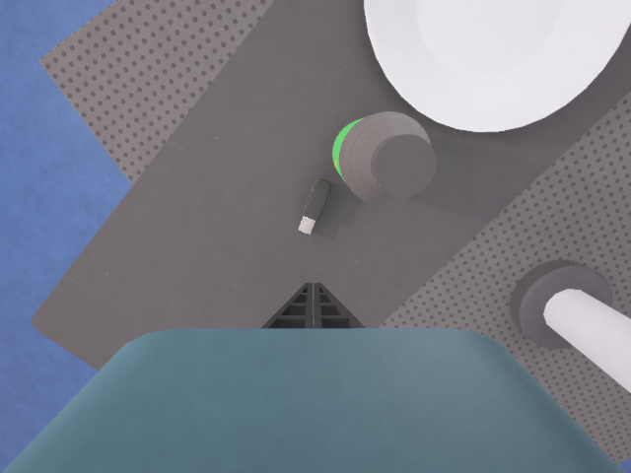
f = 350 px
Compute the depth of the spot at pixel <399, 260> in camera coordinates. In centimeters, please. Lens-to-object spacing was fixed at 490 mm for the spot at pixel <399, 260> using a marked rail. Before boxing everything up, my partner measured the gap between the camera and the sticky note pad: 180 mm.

49cm

